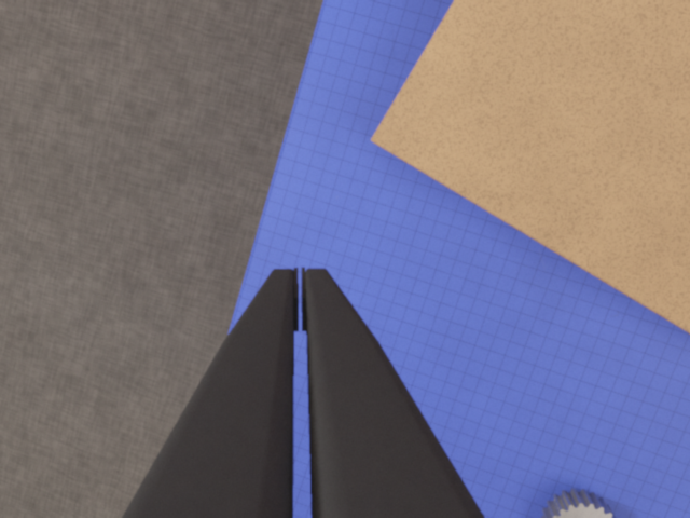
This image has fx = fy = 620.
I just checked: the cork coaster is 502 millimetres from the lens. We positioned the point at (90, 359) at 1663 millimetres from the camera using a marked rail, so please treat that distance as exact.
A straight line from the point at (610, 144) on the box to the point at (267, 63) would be 1240 millimetres long.
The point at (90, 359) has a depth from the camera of 1663 millimetres.
